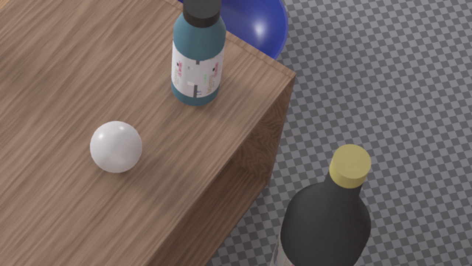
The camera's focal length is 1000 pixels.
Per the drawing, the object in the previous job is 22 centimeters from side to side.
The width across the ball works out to 4.2 centimeters.
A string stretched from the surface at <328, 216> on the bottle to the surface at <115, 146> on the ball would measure 18.3 centimeters.
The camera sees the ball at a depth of 80.6 centimeters.
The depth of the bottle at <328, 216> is 82.3 centimeters.
